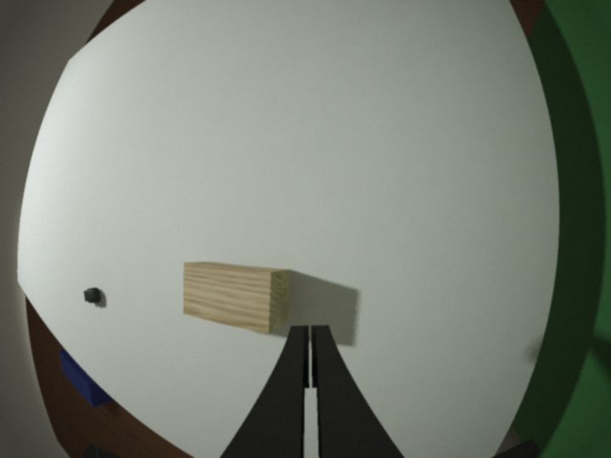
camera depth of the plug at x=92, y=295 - 0.31 meters.
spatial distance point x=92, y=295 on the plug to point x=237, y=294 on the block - 0.31 meters.
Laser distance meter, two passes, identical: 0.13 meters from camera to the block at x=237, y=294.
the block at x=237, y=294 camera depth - 0.13 meters.
